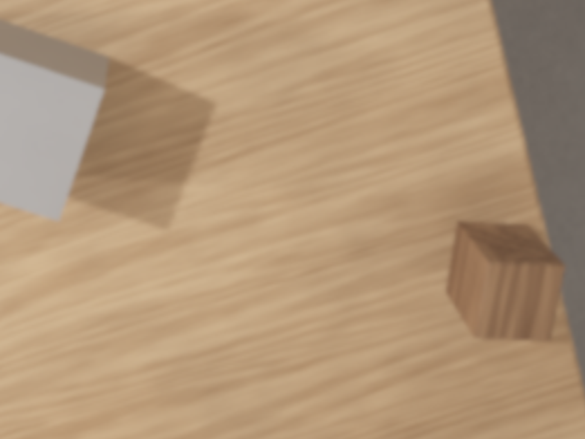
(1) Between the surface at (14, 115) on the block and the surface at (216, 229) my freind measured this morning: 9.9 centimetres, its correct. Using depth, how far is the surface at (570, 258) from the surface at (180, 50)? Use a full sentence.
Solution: The distance from the surface at (570, 258) to the surface at (180, 50) is 81.3 centimetres.
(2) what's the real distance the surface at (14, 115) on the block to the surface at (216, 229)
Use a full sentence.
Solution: Taking depth into account, the surface at (14, 115) on the block and the surface at (216, 229) are 9.9 centimetres apart.
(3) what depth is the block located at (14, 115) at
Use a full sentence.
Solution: The depth at the block located at (14, 115) is 32.4 centimetres.
